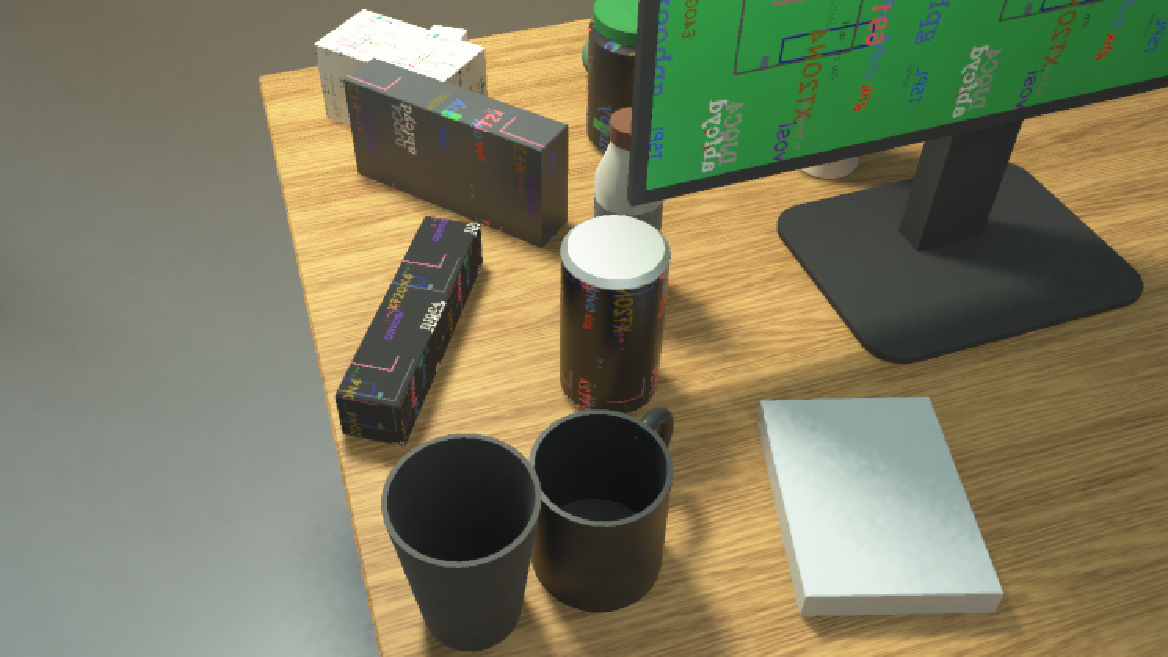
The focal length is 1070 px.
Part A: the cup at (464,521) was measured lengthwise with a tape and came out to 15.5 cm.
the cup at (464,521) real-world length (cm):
15.5
